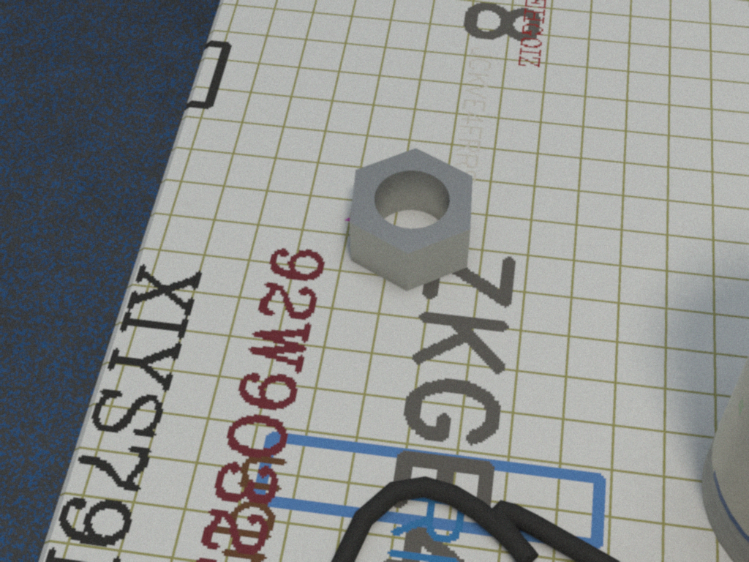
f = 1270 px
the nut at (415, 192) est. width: 1.5 inches
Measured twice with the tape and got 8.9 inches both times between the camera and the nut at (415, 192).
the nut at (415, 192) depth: 8.9 inches
